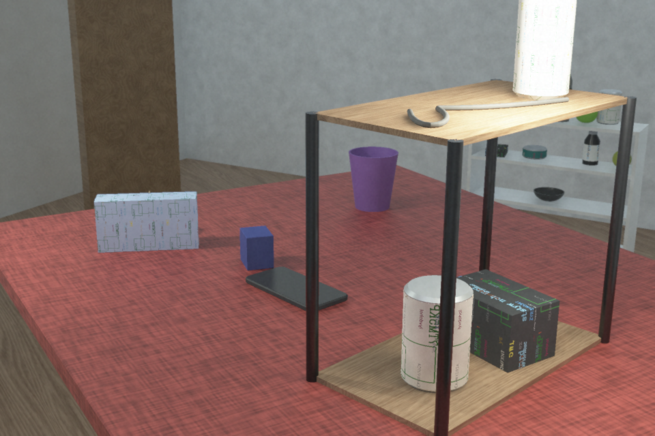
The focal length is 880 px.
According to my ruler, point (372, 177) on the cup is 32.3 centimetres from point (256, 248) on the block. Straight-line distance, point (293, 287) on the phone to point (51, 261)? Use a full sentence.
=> A straight line from point (293, 287) on the phone to point (51, 261) would be 36.8 centimetres long.
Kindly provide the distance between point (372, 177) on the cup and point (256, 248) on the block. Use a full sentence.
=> Going straight from point (372, 177) on the cup to point (256, 248) on the block covers 32.3 centimetres.
